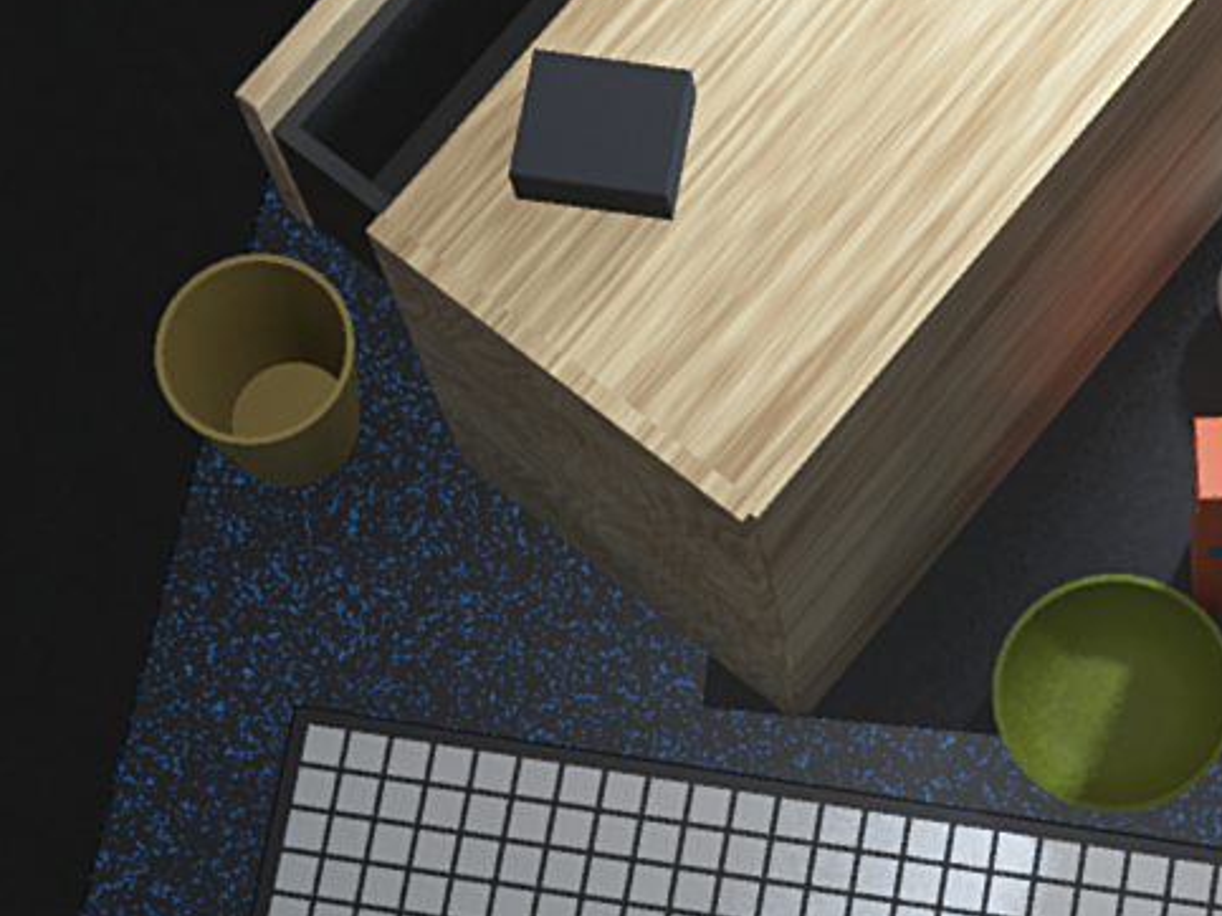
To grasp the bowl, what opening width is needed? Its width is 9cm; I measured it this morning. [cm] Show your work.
Physical span = 9.0 cm (from the question)
Answer: 9.0 cm
